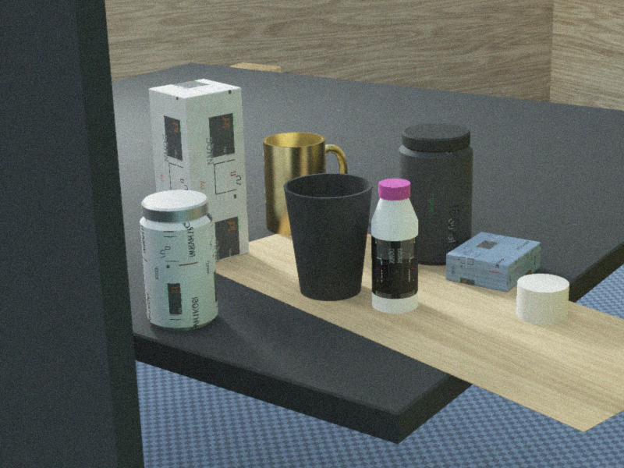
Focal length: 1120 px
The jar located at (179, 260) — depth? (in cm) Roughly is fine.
104 cm
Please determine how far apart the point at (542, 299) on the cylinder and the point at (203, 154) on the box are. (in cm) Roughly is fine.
39 cm
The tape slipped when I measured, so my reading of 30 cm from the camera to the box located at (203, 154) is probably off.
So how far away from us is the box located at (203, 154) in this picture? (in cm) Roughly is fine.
120 cm
